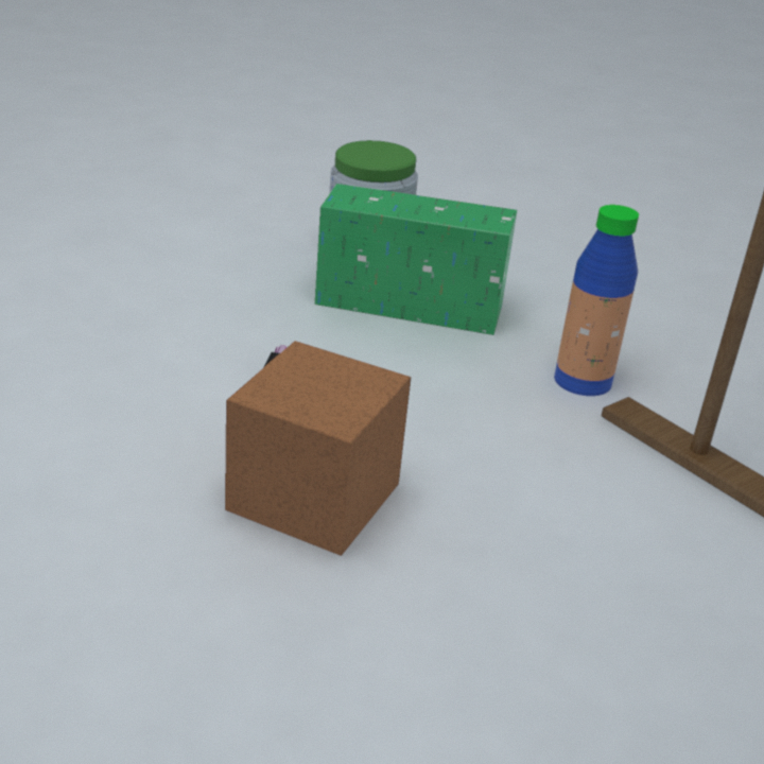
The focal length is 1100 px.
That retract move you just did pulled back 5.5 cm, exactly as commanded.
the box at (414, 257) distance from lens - 96.4 cm
